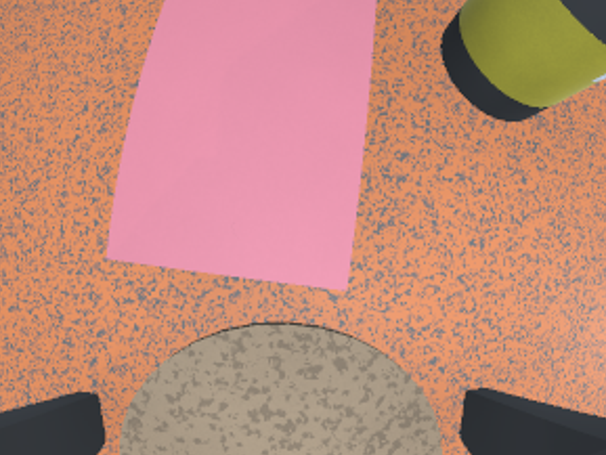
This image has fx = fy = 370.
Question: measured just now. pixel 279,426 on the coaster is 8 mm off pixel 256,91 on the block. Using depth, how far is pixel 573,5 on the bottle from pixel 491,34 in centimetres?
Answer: ~3cm

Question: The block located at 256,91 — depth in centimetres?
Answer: ~7cm

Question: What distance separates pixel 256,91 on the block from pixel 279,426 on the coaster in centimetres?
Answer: I think there's been a mix-up: it looks like 8cm, not 8 mm.

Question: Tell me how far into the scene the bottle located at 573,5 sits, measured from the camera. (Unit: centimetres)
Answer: ~5cm

